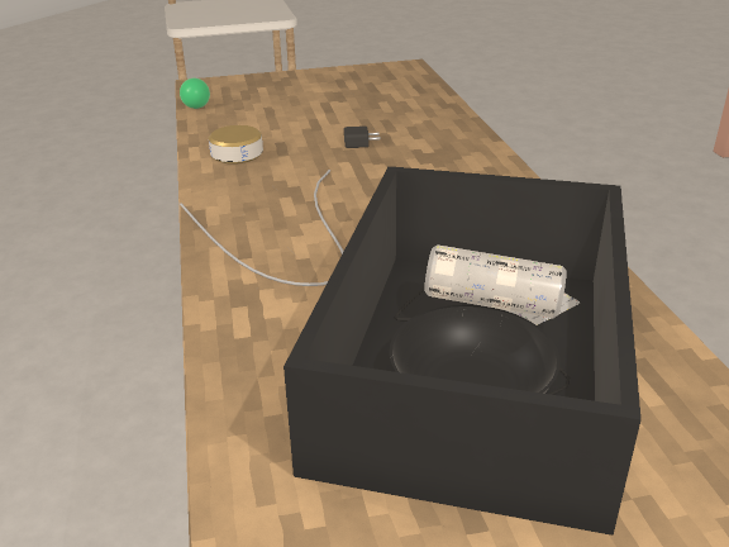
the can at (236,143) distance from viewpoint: 119 centimeters
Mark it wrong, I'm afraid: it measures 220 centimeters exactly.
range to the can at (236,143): 220 centimeters
